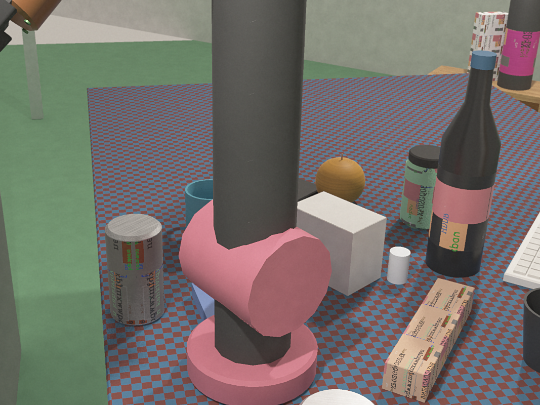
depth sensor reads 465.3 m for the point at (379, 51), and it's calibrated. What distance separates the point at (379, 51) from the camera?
I think there's been a mix-up: it looks like 465.3cm, not 465.3 m.
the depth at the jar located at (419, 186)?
around 113.2cm
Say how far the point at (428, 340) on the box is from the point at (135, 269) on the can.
around 34.1cm
